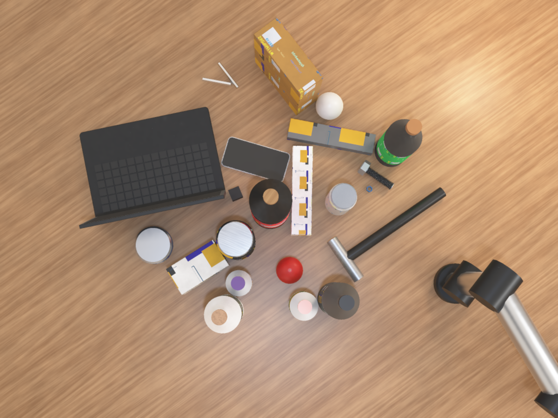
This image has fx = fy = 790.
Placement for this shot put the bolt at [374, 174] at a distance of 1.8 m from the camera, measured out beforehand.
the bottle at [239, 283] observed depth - 1.66 m.
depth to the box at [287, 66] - 1.62 m.
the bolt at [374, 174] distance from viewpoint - 1.8 m.
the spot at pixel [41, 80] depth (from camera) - 1.83 m.
